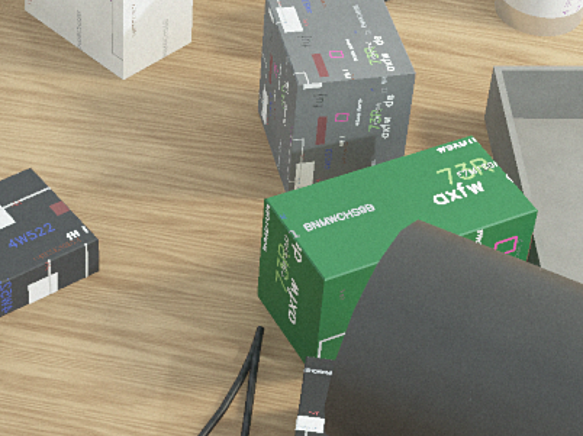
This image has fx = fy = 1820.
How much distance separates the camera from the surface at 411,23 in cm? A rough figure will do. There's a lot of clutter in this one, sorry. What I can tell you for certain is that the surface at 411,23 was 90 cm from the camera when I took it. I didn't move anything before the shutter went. 90
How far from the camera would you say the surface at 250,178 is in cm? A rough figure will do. 81
